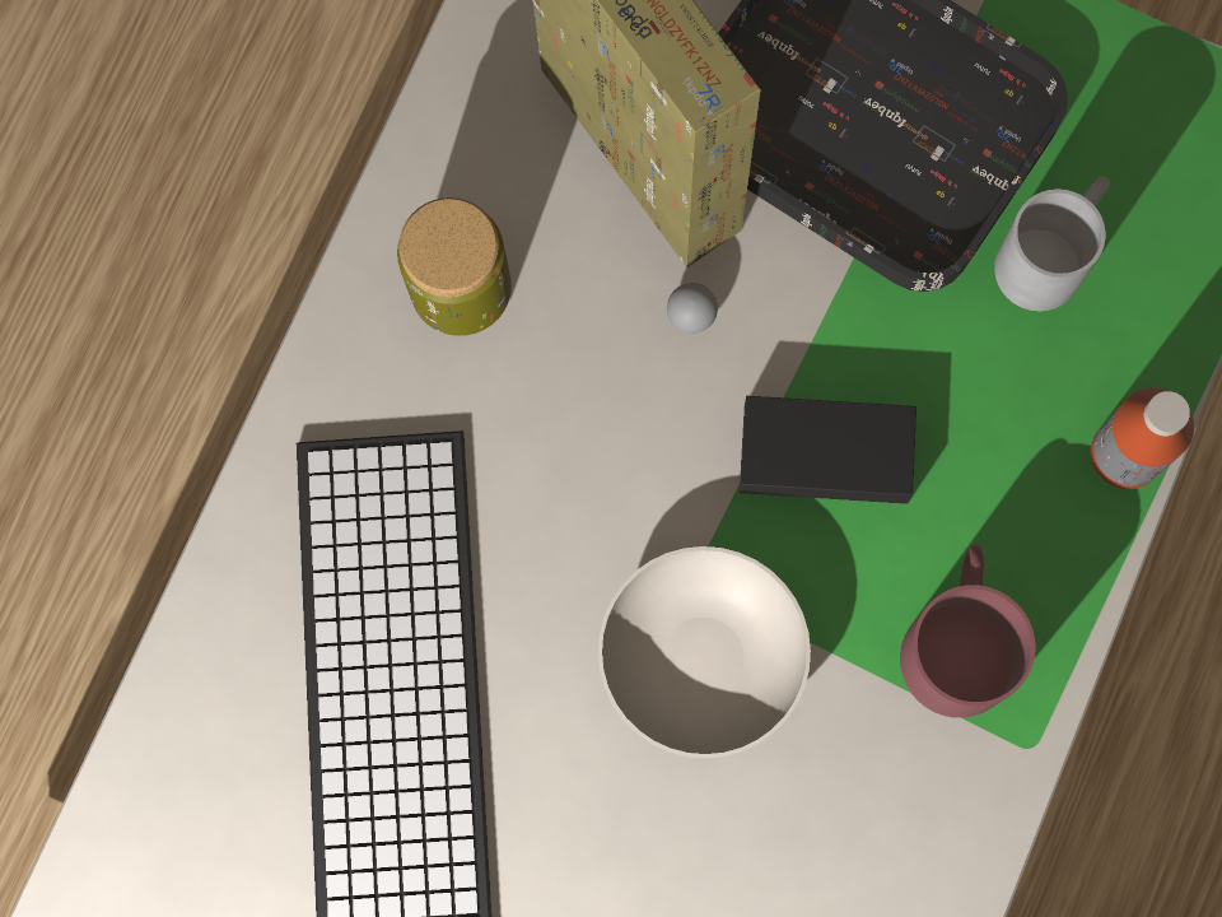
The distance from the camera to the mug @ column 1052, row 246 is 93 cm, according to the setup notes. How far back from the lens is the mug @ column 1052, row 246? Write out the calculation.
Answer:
Distance = 93.0 cm (given)
Answer: 93.0 cm
